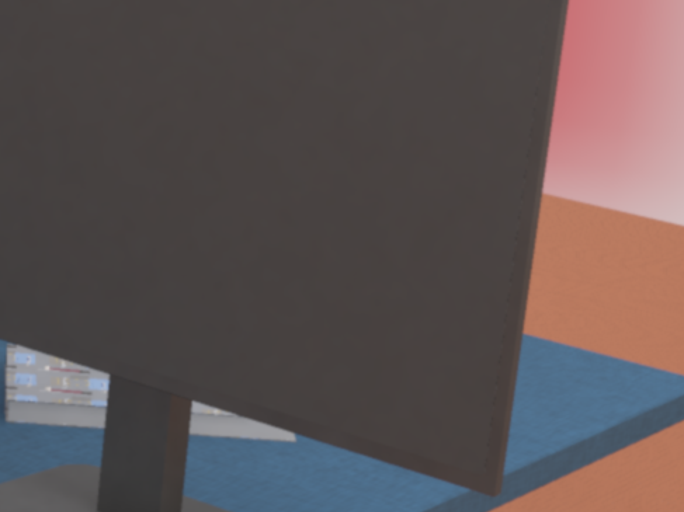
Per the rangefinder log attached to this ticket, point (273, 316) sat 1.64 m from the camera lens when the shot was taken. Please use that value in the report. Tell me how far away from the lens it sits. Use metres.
The depth is 1.64 m.
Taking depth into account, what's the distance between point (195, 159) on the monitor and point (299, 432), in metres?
0.19 m
